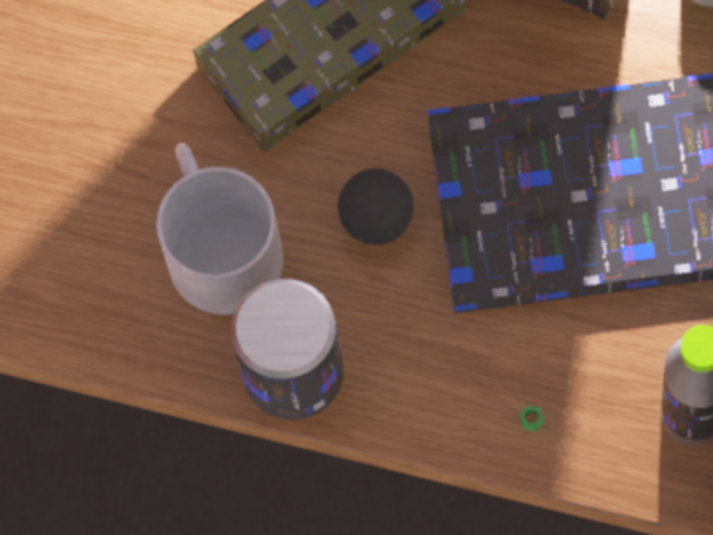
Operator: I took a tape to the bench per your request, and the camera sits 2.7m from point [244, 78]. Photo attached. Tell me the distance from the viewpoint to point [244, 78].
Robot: 2.7m
